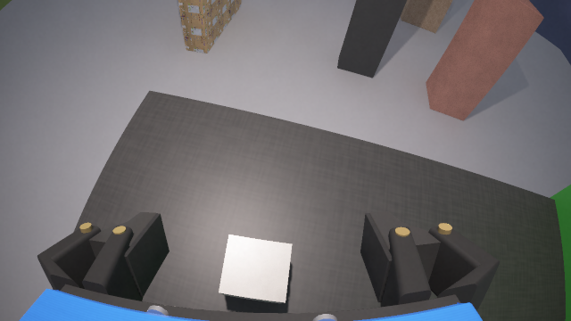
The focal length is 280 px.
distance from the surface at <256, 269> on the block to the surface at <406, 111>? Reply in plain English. Measured in 3D, the distance from the surface at <256, 269> on the block to the surface at <406, 111> is 1635 millimeters.
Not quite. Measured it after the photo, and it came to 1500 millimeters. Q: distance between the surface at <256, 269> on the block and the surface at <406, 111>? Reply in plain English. The surface at <256, 269> on the block and the surface at <406, 111> are 1500 millimeters apart.
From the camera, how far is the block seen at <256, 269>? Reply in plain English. Seen from the camera, the block seen at <256, 269> lies at a depth of 244 millimeters.
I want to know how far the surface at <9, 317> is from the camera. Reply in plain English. The distance between the lens and the surface at <9, 317> is 685 millimeters.
